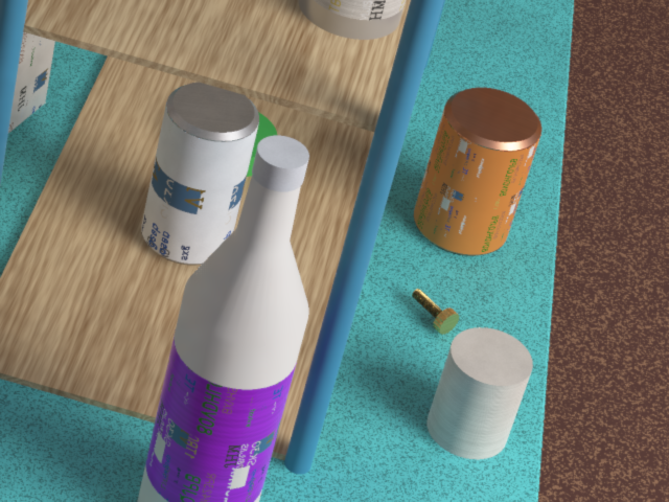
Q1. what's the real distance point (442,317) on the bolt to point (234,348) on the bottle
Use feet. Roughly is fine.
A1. roughly 1 ft

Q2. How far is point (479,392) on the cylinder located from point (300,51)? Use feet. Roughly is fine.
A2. roughly 1 ft

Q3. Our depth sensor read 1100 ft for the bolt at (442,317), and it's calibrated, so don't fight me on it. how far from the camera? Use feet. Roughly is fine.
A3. About 6 ft, going by the photo. Is 1100 ft a typo?

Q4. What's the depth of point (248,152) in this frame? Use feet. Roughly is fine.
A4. roughly 5 ft

